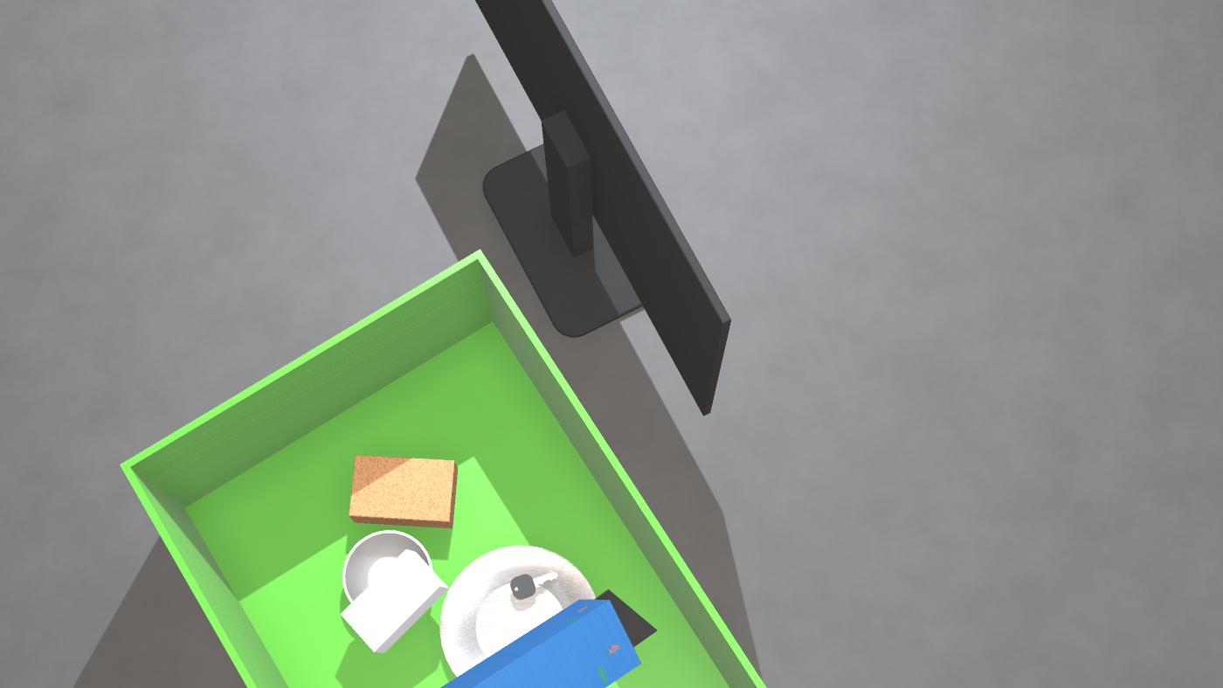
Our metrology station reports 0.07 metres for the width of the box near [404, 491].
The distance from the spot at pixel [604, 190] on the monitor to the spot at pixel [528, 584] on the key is 0.42 metres.
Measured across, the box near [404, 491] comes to 0.07 metres.
